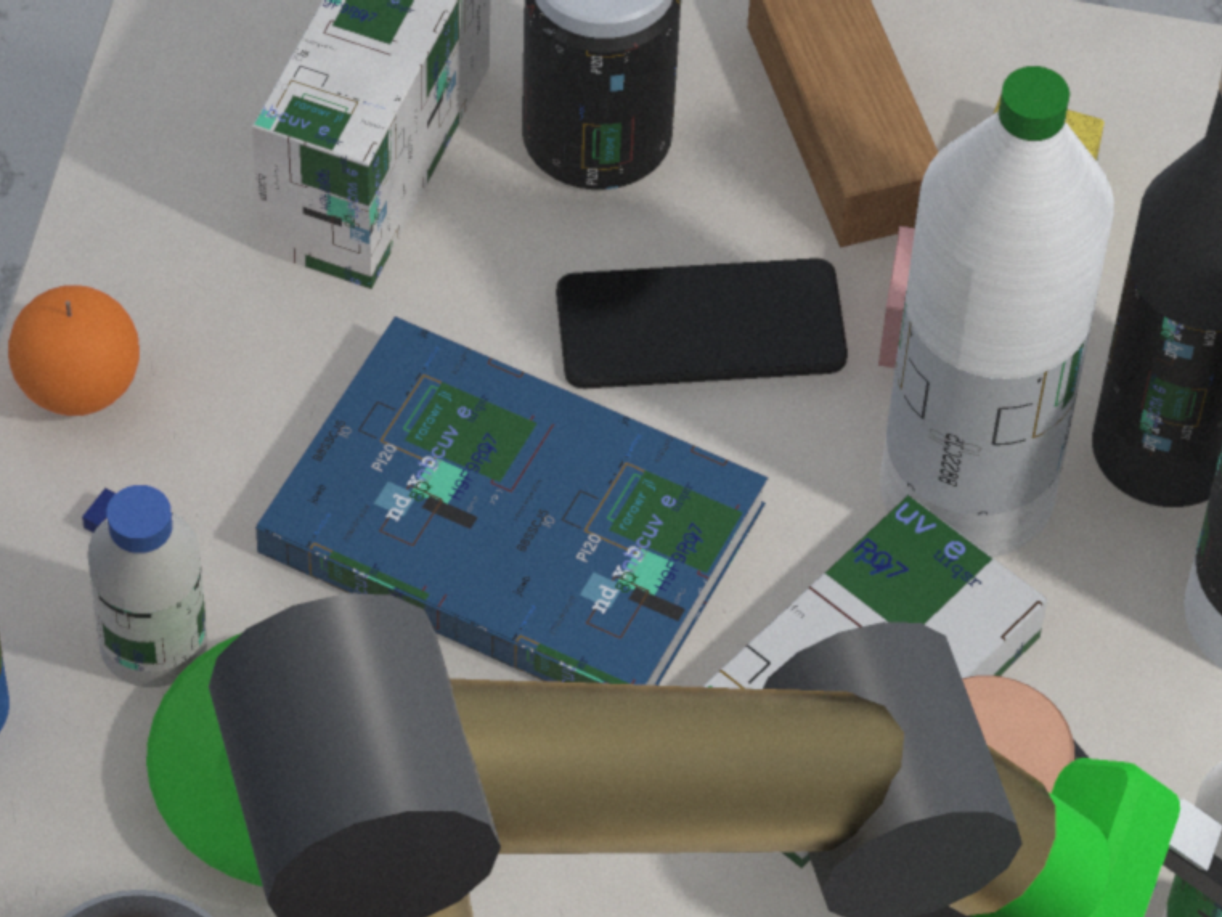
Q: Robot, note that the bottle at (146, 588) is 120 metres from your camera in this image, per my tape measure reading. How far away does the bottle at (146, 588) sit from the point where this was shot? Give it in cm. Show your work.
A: 120 metres can't be right, so I'll go by the picture.
True span ≈ 5.2 cm
Endpoints: (91, 592), (201, 580)
Span in pixels = √((201 − 91)² + (592 − 580)²) = 111 px
Focal length ≈ 4460 px
Depth = focal length × true span / span in pixels = 4460 × 5.2 / 111 = 208.9 cm
